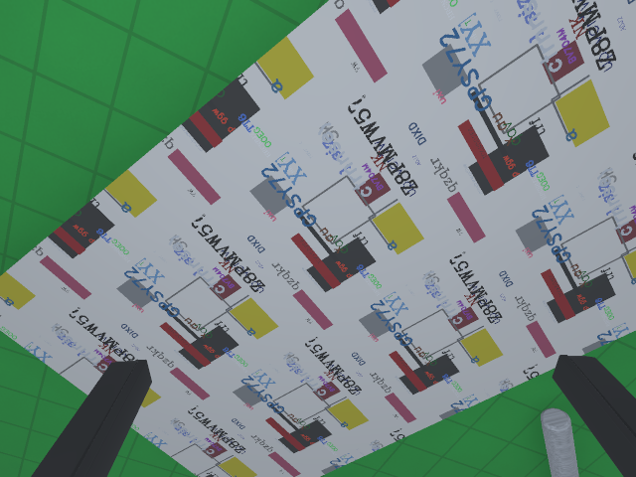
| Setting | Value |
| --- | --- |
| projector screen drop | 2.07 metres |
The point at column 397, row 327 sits 0.14 metres from the camera.
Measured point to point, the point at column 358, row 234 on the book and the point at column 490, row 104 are 0.05 metres apart.
